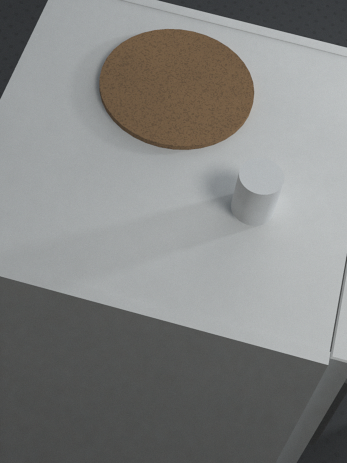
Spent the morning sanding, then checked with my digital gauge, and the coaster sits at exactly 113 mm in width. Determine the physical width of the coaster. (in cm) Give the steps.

Physical size = 11.3 cm (as stated)
Answer: 11.3 cm
